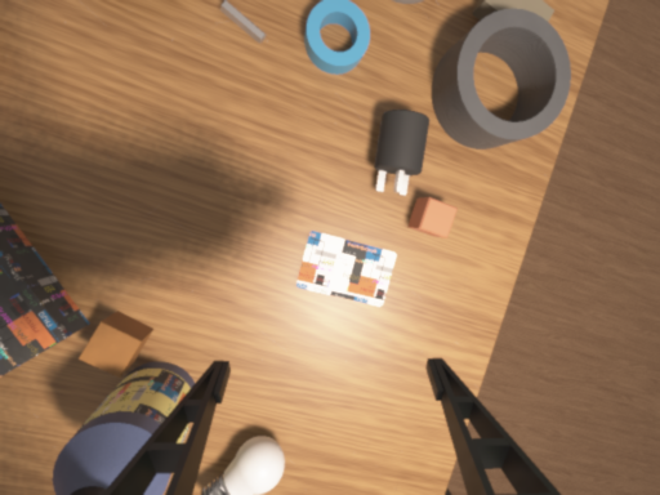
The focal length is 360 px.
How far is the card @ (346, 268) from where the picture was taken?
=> 0.339 m.
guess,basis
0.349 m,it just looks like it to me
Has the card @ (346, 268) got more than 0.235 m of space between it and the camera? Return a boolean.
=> True
